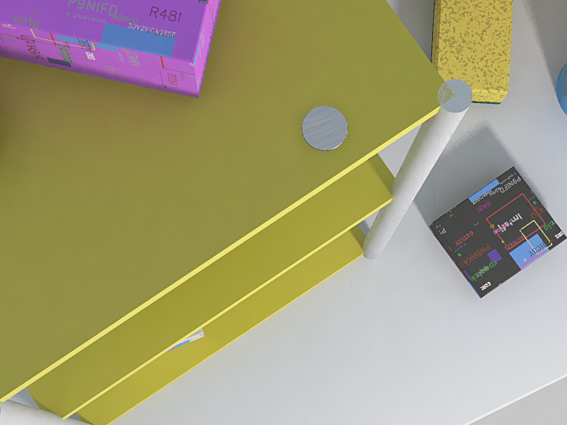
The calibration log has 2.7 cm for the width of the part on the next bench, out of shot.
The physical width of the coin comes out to 2.3 cm.
